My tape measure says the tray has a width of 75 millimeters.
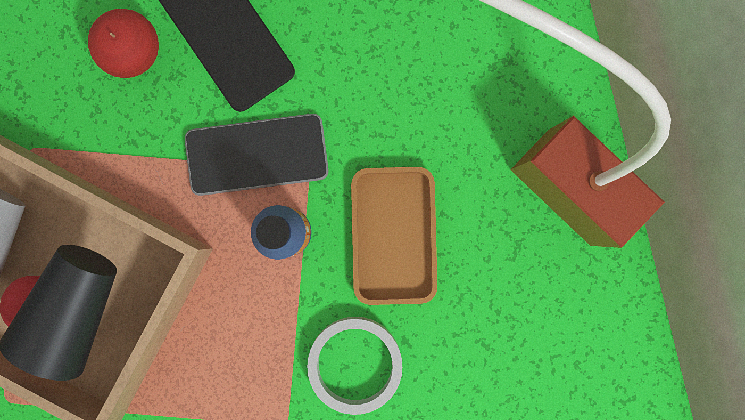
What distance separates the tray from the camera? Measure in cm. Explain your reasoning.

True span = 7.5 cm (given)
Edge pixels: (352, 236), (435, 234)
Apparent span = √((435 - 352)² + (236 - 234)²) = 83 px
Focal length ≈ 830 px
Depth = focal length · true span / apparent span = 830 · 7.5 / 83 = 75.0 cm
